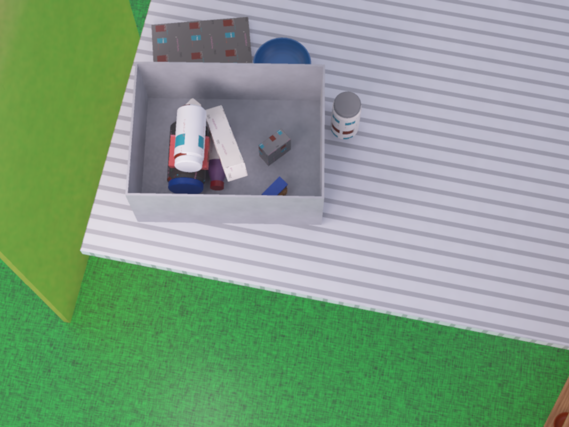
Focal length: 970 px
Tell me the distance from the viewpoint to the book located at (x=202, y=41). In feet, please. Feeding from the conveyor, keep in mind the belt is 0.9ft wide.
7.4ft

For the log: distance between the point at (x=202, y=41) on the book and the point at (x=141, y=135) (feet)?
0.9ft

